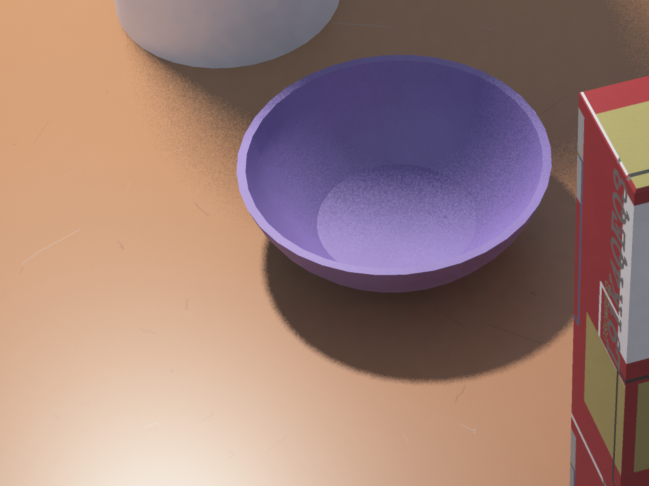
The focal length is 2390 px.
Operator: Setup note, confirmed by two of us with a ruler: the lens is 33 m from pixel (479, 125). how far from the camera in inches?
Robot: I think there's been a mix-up: it looks like 33 inches, not 33 m.
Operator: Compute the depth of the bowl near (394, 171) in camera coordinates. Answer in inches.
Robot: Looks like 33.3 inches.
